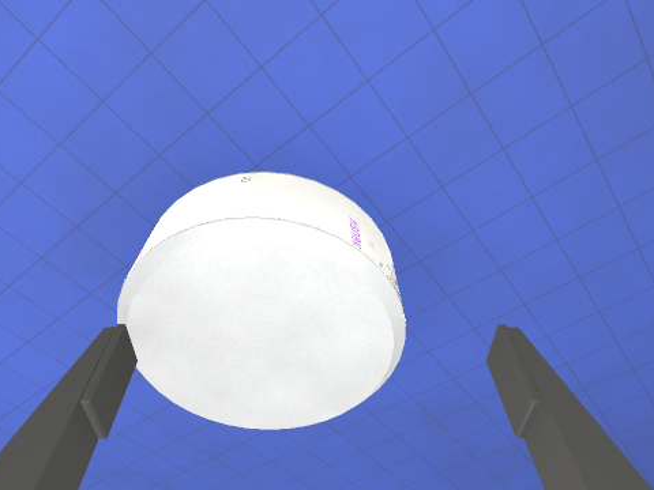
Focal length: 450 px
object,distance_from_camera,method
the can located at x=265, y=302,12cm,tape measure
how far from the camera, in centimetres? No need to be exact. 12cm
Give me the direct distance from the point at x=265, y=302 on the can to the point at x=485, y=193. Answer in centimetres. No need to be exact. 8cm
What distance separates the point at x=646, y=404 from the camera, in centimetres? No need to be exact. 20cm
